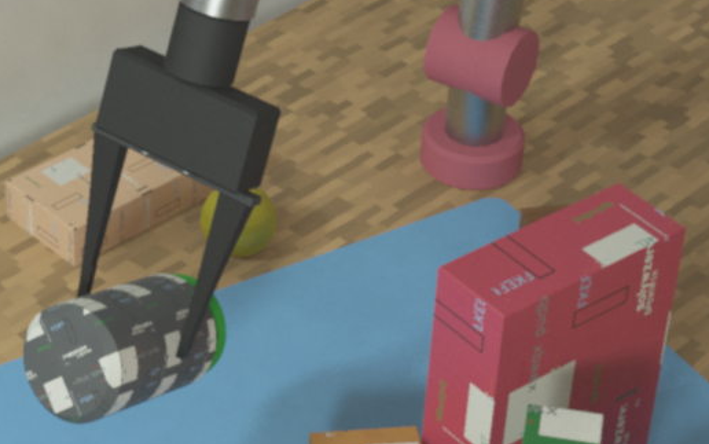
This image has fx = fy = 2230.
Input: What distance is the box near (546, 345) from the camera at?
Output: ~1.49 m
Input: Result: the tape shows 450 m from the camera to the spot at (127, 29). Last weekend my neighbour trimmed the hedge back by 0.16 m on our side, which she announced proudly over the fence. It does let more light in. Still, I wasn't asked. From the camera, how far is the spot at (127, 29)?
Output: It looks closer to 2.04 m, so I'd double-check that 450 m.
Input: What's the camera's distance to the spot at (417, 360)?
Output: ~1.73 m
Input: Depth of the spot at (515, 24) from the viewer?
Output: ~1.85 m
